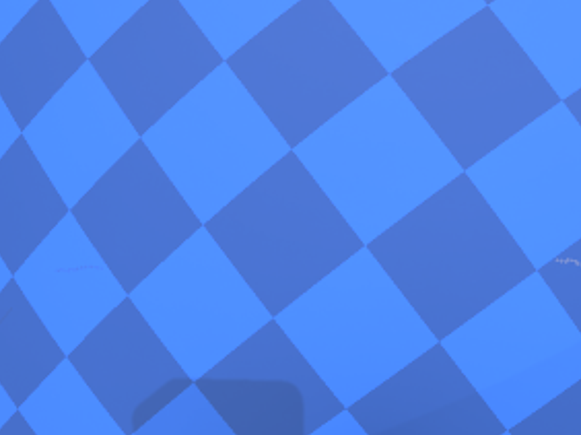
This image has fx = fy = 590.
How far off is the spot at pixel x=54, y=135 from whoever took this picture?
Approx. 122 mm.
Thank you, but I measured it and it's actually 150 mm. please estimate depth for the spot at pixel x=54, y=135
150 mm.
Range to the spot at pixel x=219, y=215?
Approx. 139 mm.
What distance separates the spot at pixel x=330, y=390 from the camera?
Approx. 134 mm.
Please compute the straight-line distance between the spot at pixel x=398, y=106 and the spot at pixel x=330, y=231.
Approx. 32 mm.
